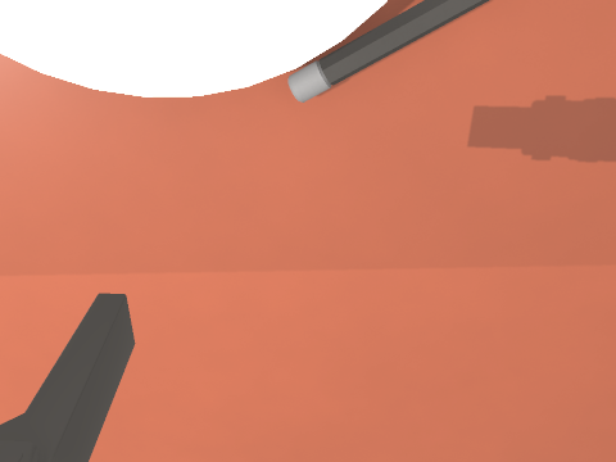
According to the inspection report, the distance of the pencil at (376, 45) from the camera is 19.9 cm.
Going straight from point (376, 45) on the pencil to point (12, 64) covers 13 cm.
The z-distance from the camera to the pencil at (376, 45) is 19.9 cm.
